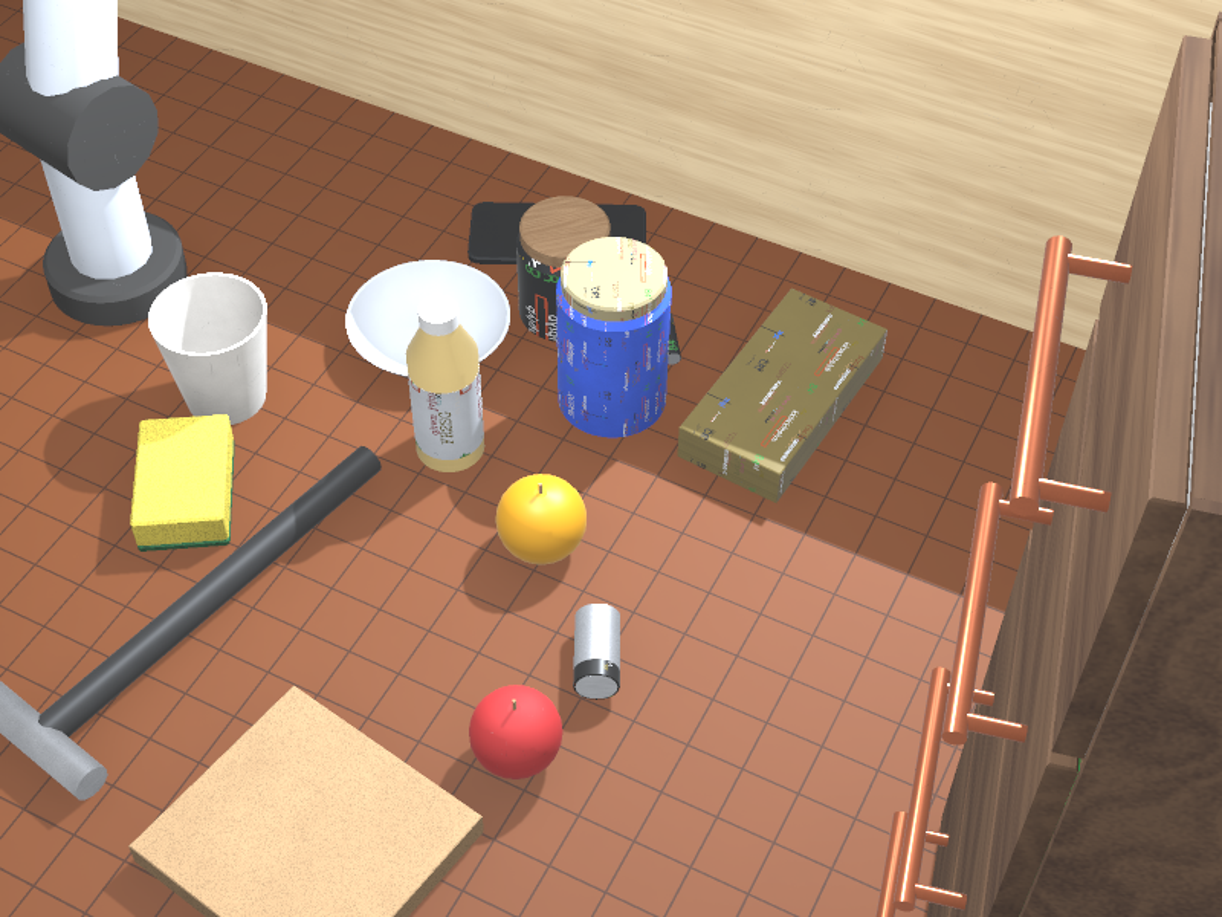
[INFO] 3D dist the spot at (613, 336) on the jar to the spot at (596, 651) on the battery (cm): 24.1
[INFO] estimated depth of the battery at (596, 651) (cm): 124.3
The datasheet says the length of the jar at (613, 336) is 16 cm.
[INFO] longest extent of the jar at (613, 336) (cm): 16
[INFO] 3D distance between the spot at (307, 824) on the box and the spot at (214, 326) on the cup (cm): 45.4
